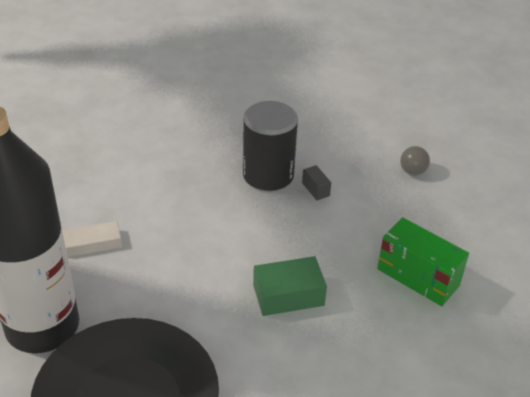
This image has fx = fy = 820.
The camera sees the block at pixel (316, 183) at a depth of 1132 mm.
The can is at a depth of 1096 mm.
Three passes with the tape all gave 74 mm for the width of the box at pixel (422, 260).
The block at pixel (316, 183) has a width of 33 mm.
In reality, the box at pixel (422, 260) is 74 mm wide.
